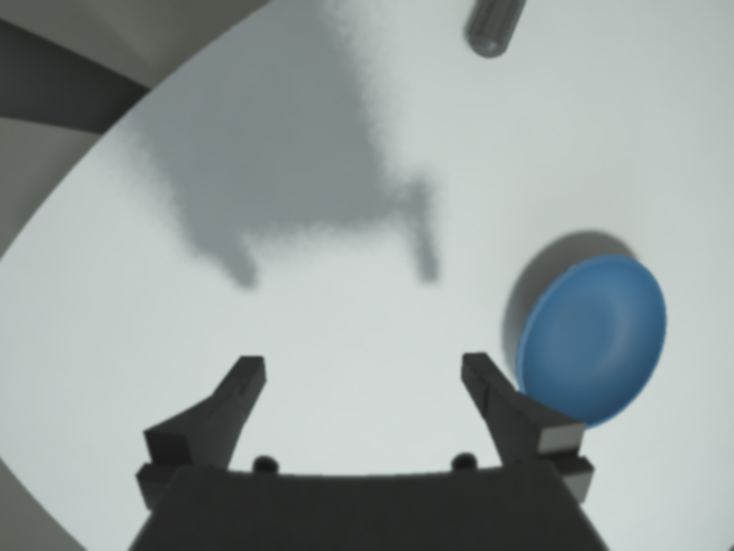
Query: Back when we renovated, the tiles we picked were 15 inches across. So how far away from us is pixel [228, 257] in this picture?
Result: About 7.1 inches
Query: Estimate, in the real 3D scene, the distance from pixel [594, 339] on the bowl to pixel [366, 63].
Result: About 7.2 inches
